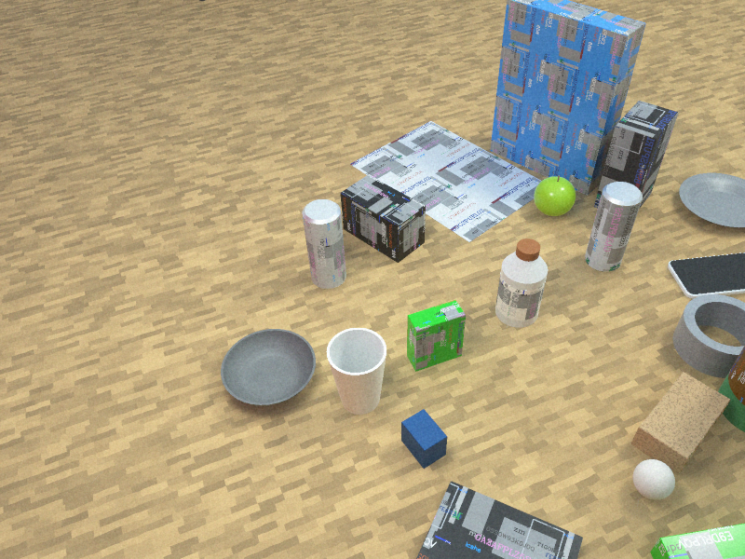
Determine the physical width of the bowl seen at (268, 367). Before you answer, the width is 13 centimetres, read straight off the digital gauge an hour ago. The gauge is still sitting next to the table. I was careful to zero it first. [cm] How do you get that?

True size ≈ 13.0 cm (given)
There's nothing to calculate: the width is 13.0 cm.
